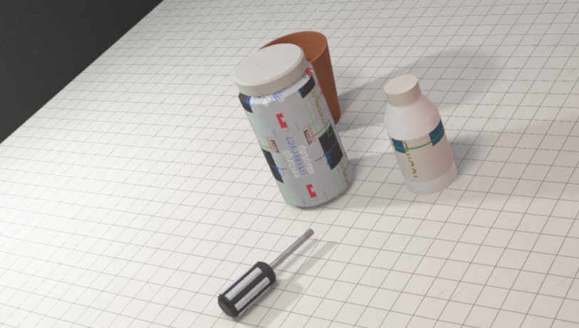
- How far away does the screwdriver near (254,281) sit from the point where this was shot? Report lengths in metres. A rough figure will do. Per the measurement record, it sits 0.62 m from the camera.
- The camera is separated from the screwdriver near (254,281) by 0.62 m.
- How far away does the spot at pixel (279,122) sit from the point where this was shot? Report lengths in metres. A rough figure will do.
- The range from the camera to the spot at pixel (279,122) is 0.65 m.
